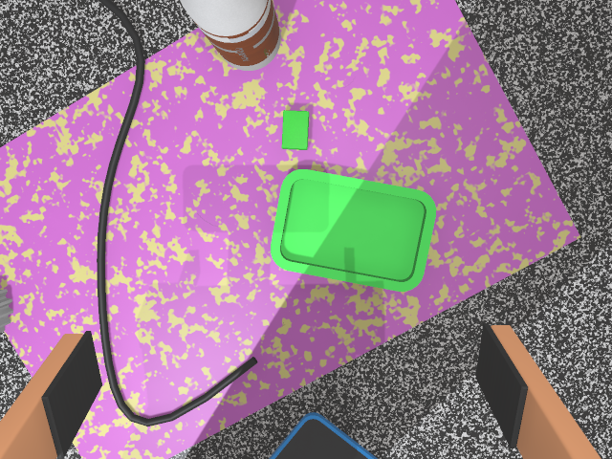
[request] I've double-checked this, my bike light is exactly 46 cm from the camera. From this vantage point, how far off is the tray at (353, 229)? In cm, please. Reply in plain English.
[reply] Its depth is about 36.2 cm.
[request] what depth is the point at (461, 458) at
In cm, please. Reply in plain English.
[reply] About 37.8 cm from the camera.
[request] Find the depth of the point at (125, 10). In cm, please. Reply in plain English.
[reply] Approximately 35.8 cm.
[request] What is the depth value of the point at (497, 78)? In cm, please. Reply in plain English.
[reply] Around 35.4 cm.
